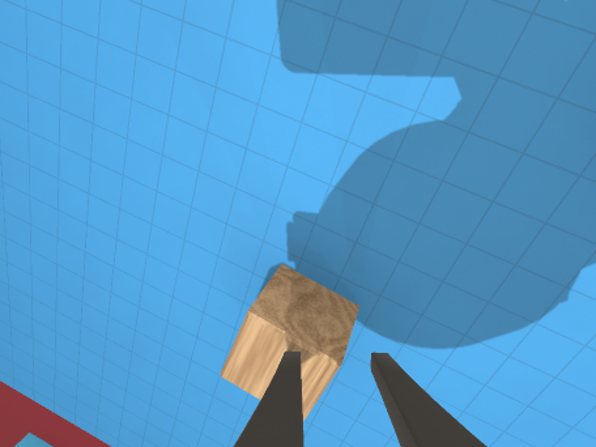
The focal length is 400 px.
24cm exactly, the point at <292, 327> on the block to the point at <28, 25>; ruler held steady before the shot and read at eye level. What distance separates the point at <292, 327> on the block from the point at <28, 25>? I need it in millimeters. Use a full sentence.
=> A string stretched from the point at <292, 327> on the block to the point at <28, 25> would measure 240 millimeters.
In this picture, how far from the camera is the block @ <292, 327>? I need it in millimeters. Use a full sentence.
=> The camera is separated from the block @ <292, 327> by 206 millimeters.
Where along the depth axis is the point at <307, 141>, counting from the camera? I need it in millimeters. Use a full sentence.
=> The point at <307, 141> is at a depth of 213 millimeters.
